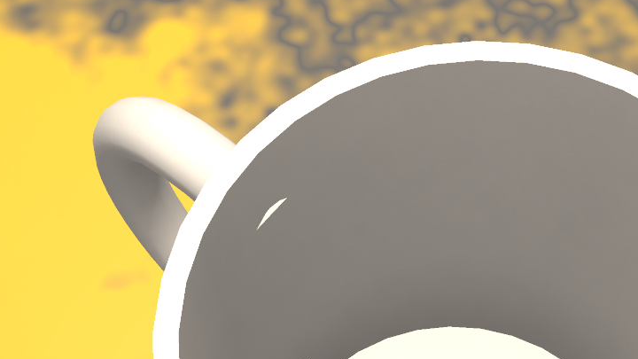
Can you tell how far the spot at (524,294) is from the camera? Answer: roughly 22.4 centimetres
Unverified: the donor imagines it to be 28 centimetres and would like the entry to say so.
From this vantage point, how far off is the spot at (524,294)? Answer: roughly 22.4 centimetres
